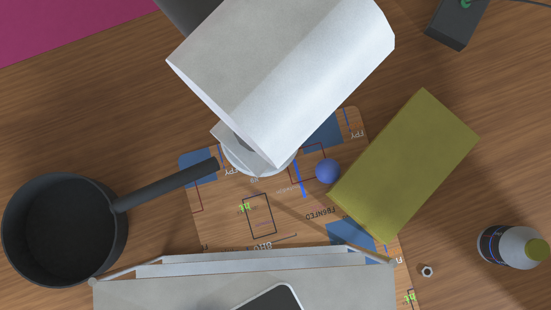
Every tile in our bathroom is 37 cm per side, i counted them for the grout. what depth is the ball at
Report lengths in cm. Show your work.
Real span ≈ 3.8 cm
Endpoints: (315, 170), (340, 170)
Apparent span = 340 - 315 = 25 px
Focal length ≈ 720 px
Depth = focal length × real span / apparent span = 720 × 3.8 / 25 = 109.4 cm
